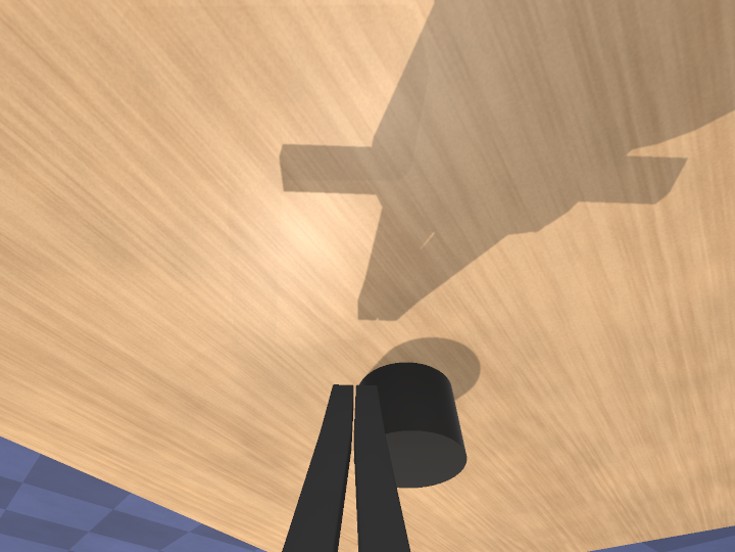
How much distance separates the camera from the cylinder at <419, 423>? 0.116 m.
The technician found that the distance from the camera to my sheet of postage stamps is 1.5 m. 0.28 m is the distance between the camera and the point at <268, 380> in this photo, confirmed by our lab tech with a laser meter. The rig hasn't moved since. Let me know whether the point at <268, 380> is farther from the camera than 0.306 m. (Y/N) N.
